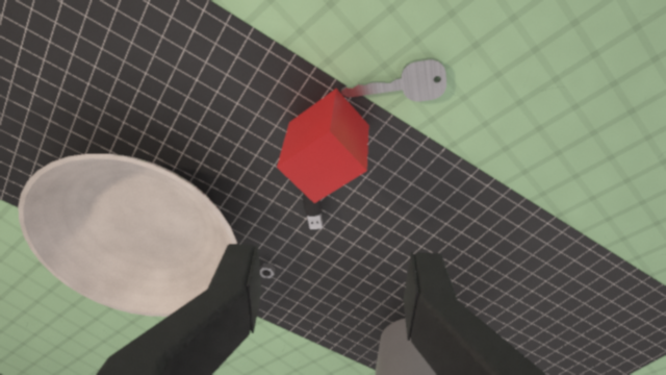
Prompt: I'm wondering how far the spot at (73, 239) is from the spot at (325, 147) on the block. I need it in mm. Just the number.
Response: 208

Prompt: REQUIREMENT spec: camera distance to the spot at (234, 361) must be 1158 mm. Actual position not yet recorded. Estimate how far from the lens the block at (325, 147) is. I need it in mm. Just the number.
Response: 257

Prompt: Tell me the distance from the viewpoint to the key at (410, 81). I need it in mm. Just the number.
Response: 278

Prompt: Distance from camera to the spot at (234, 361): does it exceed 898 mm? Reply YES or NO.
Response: NO.

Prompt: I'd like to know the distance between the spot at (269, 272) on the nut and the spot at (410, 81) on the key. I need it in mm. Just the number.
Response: 177

